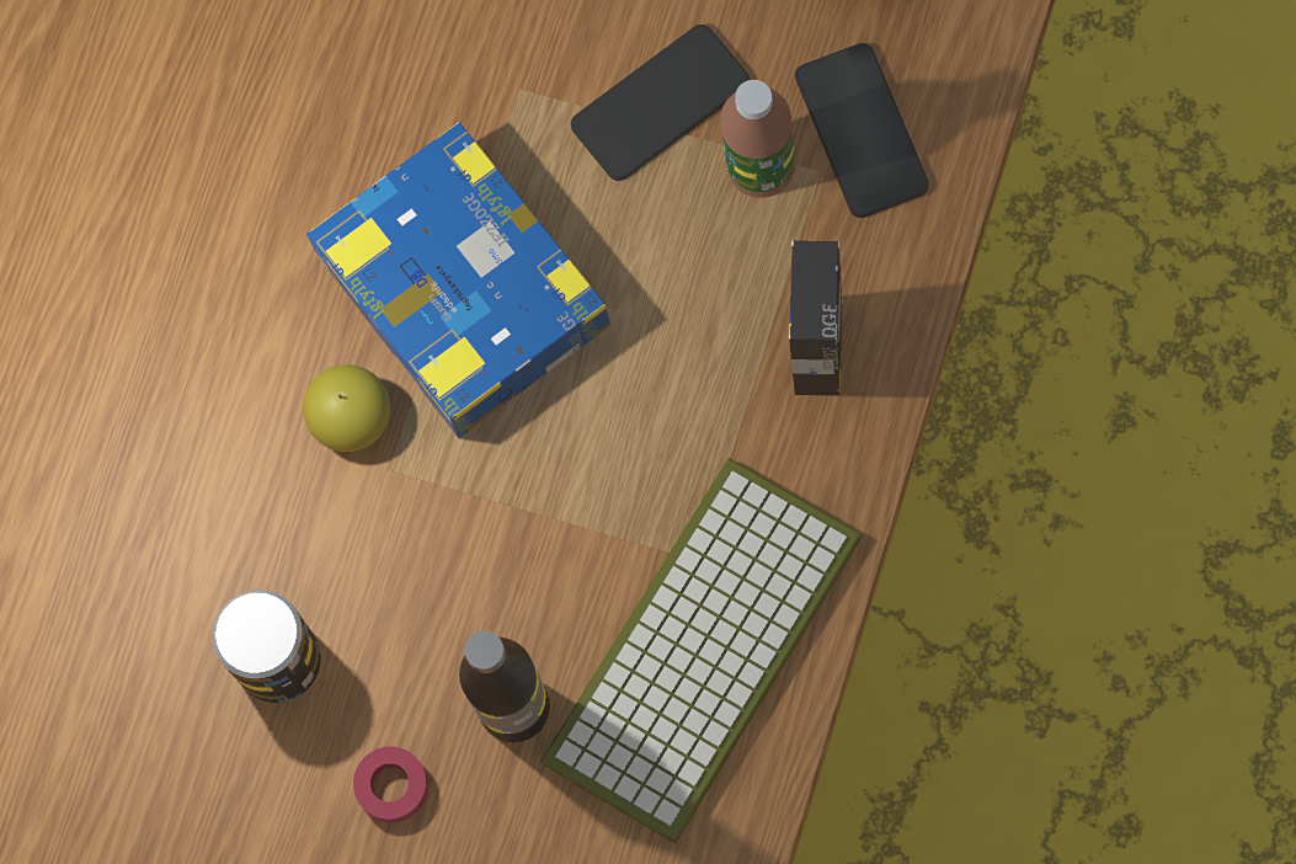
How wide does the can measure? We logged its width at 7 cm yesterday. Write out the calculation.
Physical size ~ 7.0 cm (given)
Answer: 7.0 cm
